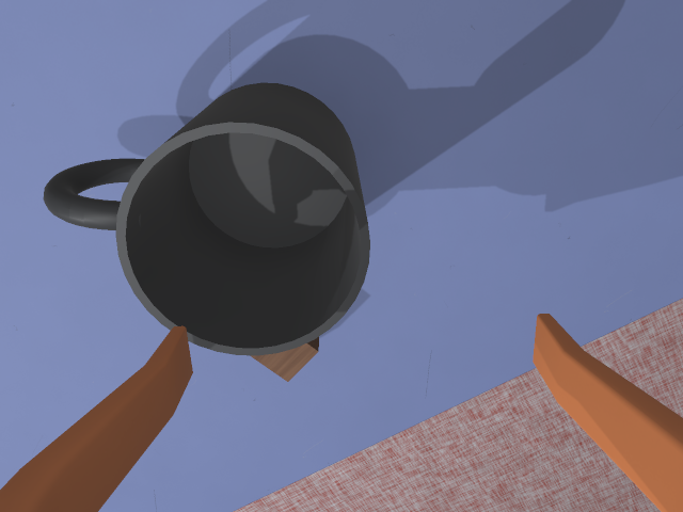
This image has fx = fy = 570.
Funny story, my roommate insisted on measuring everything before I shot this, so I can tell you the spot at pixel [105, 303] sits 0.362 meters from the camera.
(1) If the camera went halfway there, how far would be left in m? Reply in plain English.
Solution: Going by the figure you gave, it's 0.181 metres.
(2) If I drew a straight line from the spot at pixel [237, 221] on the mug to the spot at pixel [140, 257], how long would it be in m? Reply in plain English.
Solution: The segment joining the spot at pixel [237, 221] on the mug and the spot at pixel [140, 257] has a length of 0.104 metres.
